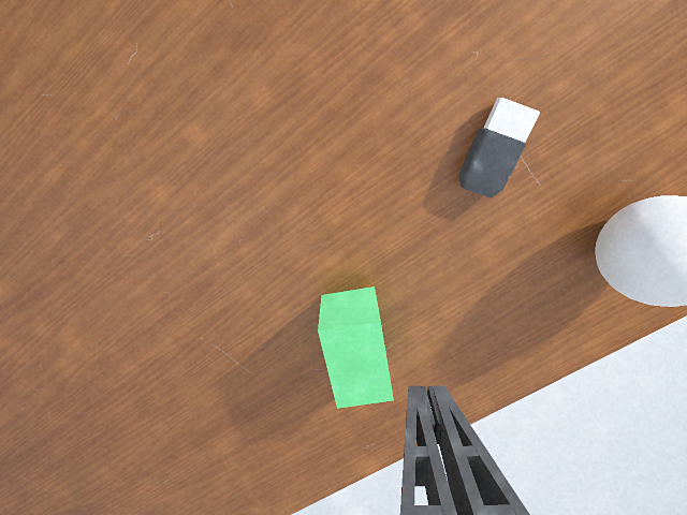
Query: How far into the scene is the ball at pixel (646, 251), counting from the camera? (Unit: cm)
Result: 16.8 centimetres
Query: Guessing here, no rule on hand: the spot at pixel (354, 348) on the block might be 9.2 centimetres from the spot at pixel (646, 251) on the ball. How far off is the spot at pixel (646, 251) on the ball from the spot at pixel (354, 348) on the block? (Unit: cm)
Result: 14.8 centimetres
